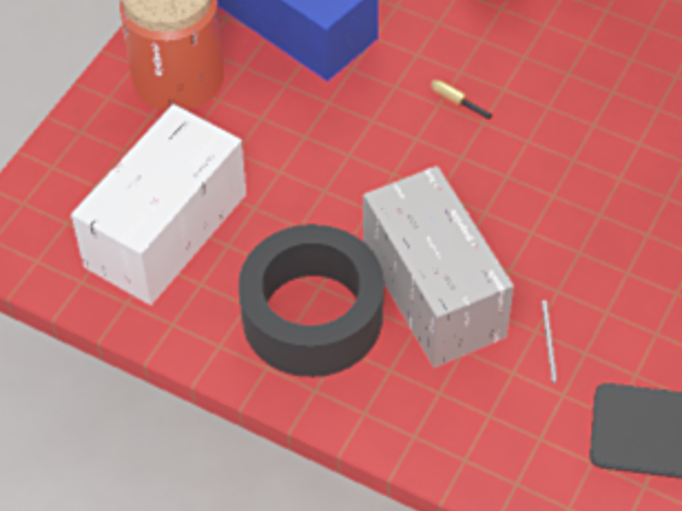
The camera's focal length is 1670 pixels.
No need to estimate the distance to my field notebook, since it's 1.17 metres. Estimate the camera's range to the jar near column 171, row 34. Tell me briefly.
The jar near column 171, row 34 sits 1.37 metres from the camera.
